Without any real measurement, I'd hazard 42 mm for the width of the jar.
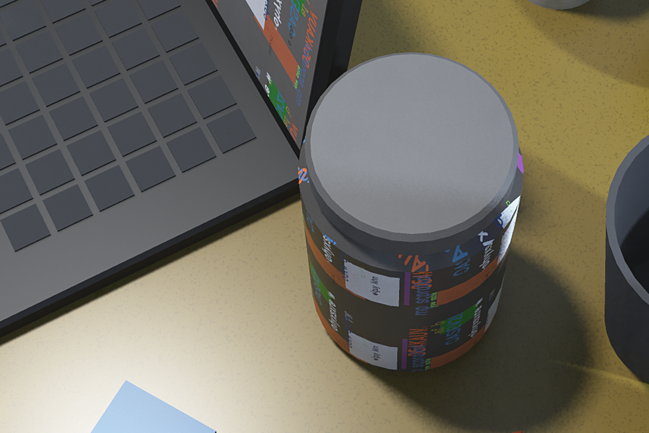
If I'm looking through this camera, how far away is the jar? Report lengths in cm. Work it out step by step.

Real size ≈ 7.5 cm
Edge pixels: (304, 224), (519, 198)
Size in the image = √((519 - 304)² + (224 - 198)²) = 217 px
Focal length ≈ 1410 px
Distance from the camera = focal length × real size / size in the image = 1410 × 7.5 / 217 = 48.7 cm
